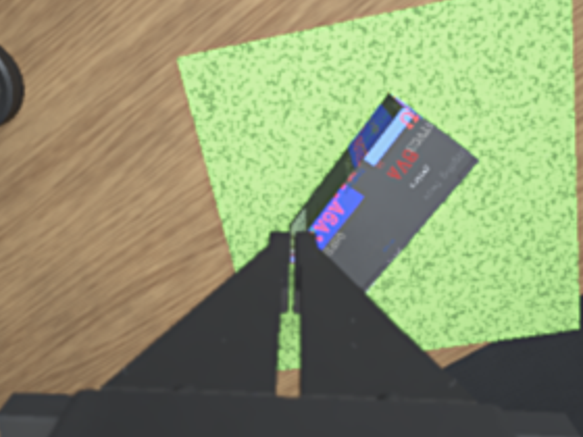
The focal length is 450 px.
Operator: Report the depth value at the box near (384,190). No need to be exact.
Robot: 37cm.
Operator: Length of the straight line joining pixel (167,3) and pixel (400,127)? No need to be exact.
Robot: Roughly 23cm in a straight line.
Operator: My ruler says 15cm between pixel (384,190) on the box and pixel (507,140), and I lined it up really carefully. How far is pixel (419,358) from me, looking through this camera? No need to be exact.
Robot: The camera is 10cm from pixel (419,358).
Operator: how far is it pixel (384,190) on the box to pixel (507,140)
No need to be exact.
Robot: I get 15cm.
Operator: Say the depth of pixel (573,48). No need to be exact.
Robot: Depth: 39cm.
